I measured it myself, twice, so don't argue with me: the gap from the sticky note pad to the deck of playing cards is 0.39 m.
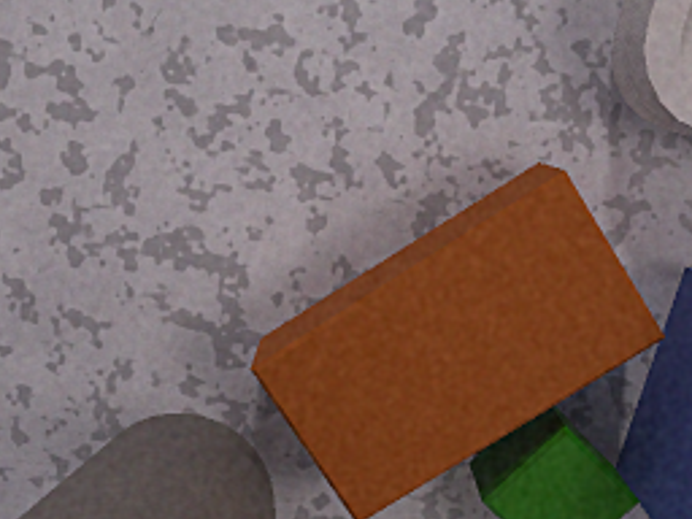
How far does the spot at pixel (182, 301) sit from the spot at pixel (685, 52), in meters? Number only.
0.146
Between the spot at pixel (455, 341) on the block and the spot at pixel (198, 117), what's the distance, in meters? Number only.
0.088
